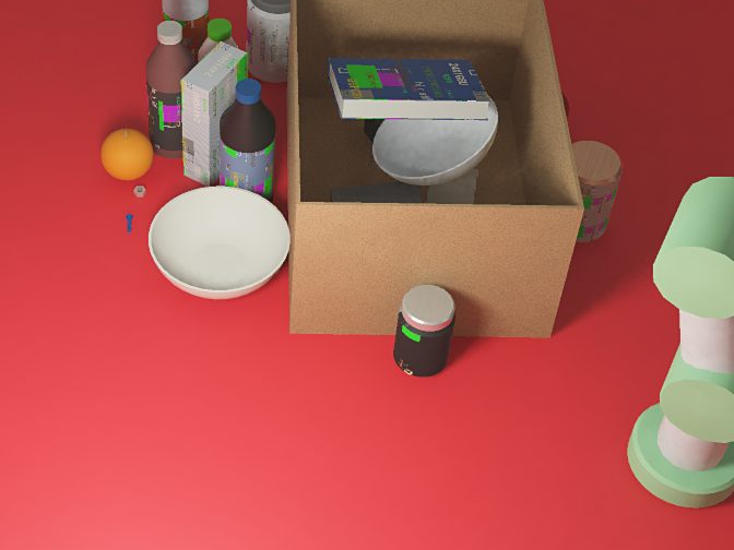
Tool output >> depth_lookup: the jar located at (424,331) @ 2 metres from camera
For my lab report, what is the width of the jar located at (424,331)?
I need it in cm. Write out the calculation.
Distance ≈ 200.0 cm (as stated)
Edges: (396, 326), (451, 334)
Apparent span = √((451 − 396)² + (334 − 326)²) = 56 px
Focal length ≈ 1480 px
Actual span = distance × apparent span / focal length = 200.0 × 56 / 1480 = 7.6 cm
